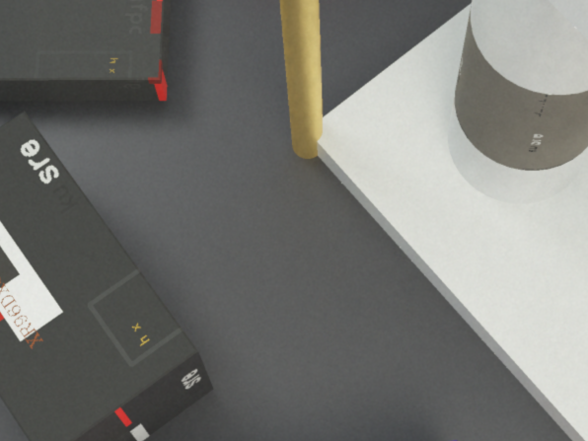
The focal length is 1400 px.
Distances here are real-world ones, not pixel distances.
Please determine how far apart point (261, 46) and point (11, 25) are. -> approximately 11.3 centimeters
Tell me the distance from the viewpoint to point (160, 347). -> approximately 52.5 centimeters
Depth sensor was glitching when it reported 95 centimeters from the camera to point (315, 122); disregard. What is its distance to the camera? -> approximately 58.5 centimeters
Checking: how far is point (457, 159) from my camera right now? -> approximately 59.2 centimeters
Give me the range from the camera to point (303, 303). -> approximately 60.1 centimeters
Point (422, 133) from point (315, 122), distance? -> approximately 5.1 centimeters
